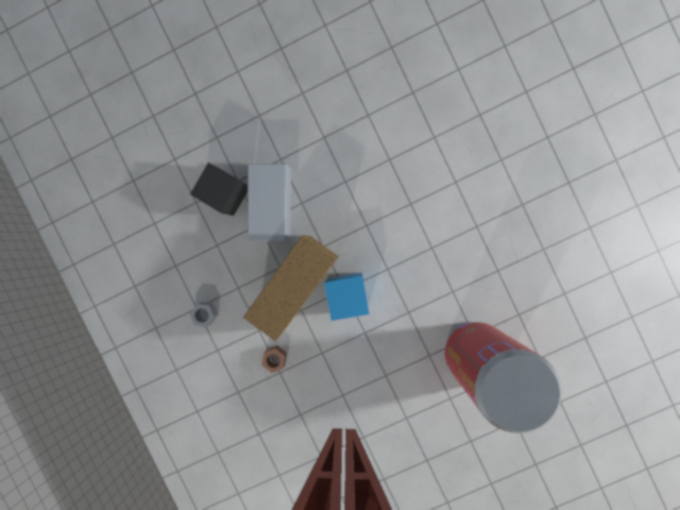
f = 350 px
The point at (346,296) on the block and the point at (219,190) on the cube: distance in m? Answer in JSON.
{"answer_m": 0.177}
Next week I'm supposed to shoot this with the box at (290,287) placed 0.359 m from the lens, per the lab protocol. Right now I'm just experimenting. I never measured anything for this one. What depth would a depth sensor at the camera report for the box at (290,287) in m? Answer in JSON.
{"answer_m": 0.345}
